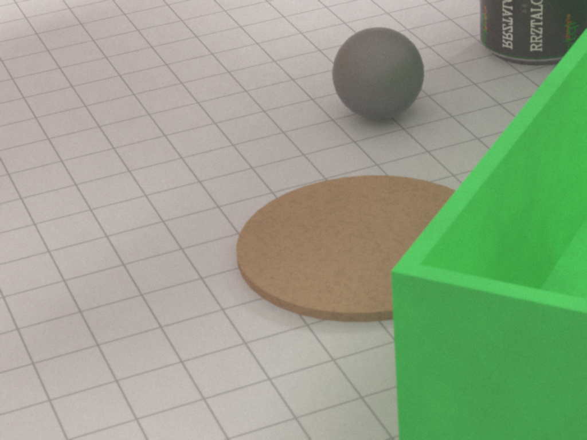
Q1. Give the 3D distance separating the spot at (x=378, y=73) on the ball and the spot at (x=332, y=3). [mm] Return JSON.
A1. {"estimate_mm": 150}

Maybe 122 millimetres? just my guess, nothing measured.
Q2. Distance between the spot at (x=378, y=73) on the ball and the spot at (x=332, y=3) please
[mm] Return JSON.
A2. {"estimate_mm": 150}

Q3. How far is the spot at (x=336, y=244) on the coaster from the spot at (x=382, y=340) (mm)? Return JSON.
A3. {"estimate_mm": 59}

